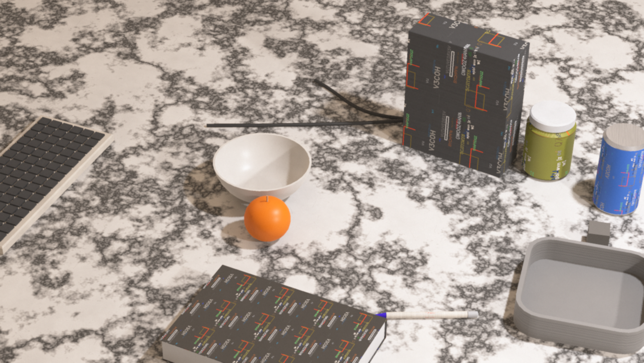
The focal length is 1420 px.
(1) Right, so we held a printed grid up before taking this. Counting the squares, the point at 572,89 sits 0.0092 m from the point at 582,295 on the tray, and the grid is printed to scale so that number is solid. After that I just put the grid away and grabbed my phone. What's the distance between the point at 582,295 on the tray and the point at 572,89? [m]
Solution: I think there's been a mix-up: it looks like 0.51 m, not 0.0092 m.
